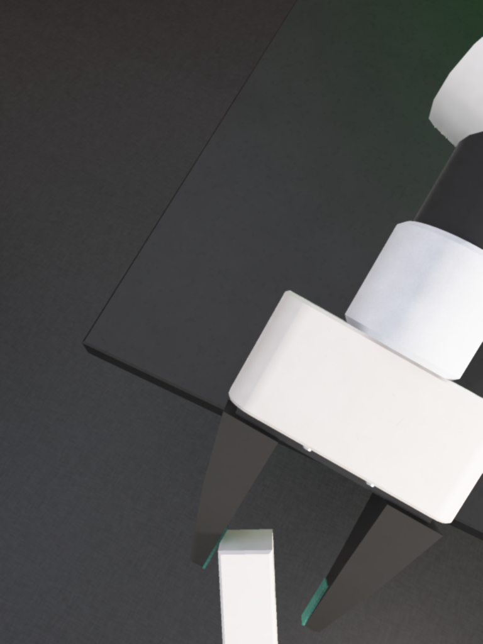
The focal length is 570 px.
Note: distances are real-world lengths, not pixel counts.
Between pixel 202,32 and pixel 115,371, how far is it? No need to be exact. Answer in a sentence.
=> In the real scene, pixel 115,371 and pixel 202,32 are separated by 105 centimetres, point to point.
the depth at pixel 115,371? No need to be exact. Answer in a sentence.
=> The z-distance from the camera to pixel 115,371 is 127 centimetres.
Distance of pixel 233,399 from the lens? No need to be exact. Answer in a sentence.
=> The camera is separated from pixel 233,399 by 27 centimetres.
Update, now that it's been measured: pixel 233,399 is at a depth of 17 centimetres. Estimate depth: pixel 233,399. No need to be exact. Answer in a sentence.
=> Pixel 233,399 is at a depth of 17 centimetres.
